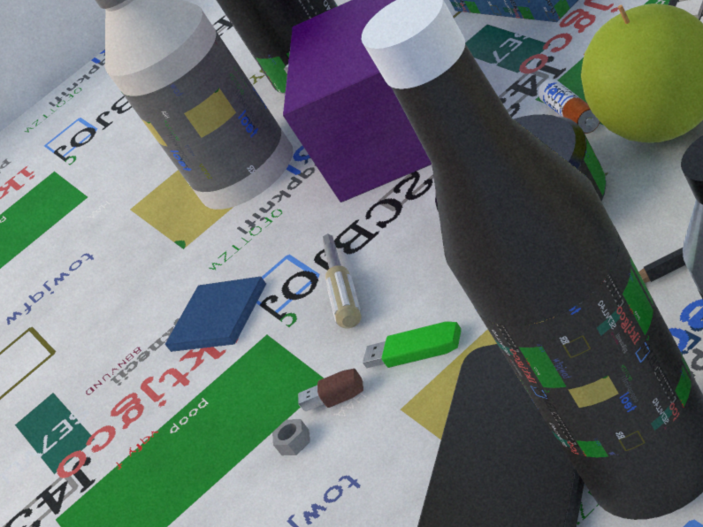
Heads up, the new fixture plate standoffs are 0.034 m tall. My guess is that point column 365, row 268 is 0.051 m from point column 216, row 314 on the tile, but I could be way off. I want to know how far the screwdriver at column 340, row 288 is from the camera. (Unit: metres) approximately 0.799 m
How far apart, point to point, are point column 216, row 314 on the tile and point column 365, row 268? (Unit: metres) approximately 0.092 m
